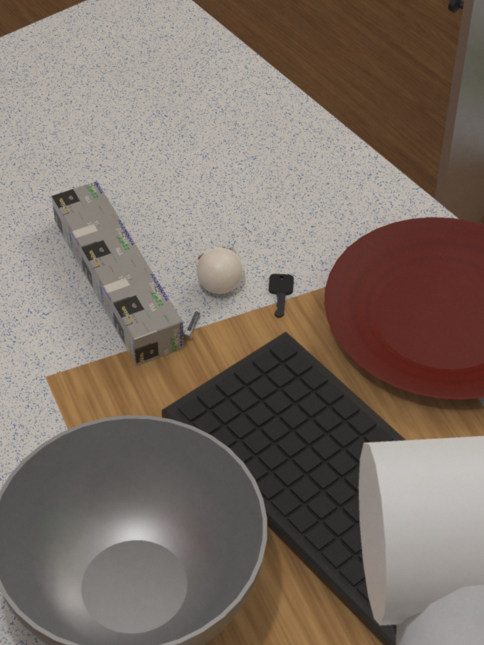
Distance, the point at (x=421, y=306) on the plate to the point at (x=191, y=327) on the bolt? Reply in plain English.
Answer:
I get 19.7 centimetres.
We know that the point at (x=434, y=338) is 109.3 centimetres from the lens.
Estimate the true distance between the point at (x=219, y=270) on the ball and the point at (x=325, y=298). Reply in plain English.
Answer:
8.8 centimetres
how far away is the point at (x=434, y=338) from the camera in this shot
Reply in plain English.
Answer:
The camera is 109.3 centimetres from the point at (x=434, y=338).
